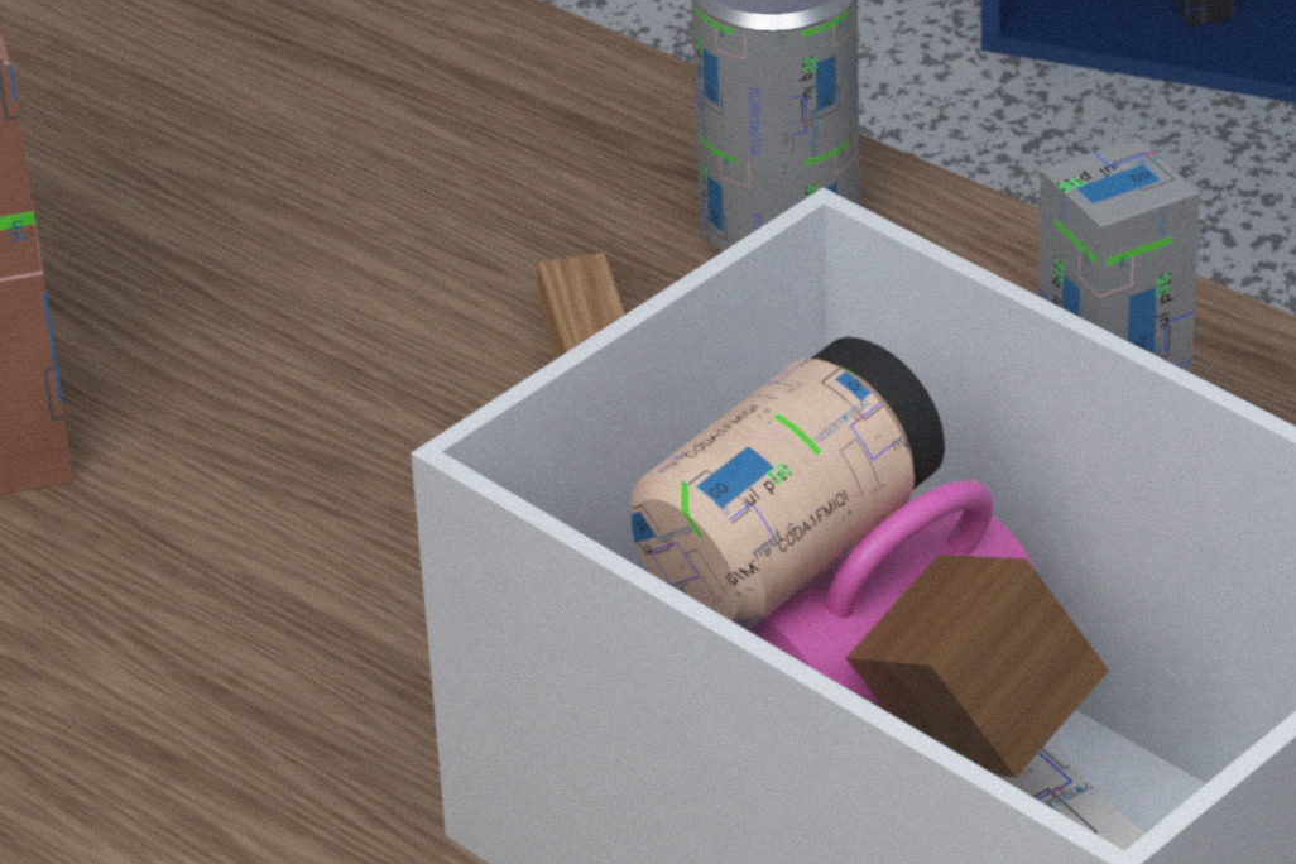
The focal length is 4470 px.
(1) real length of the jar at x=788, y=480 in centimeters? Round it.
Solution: 11 centimeters
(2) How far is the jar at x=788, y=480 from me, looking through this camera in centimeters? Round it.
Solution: 144 centimeters
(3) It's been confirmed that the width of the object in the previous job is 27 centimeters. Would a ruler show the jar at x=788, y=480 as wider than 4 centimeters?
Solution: yes
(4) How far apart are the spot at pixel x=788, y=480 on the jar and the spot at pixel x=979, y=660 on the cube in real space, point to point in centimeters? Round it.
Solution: 8 centimeters
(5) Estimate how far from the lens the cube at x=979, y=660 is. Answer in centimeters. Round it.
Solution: 143 centimeters
